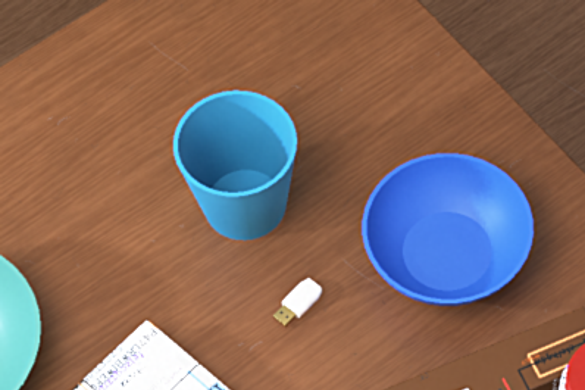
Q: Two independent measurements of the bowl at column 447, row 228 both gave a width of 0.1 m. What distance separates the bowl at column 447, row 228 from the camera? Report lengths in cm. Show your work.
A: True size ≈ 10.0 cm (your figure)
Endpoints: (363, 229), (532, 229)
Size in pixels = 532 − 363 = 169 px
Focal length ≈ 1990 px
Depth = focal length × true size ÷ size in pixels = 1990 × 10.0 ÷ 169 = 117.8 cm
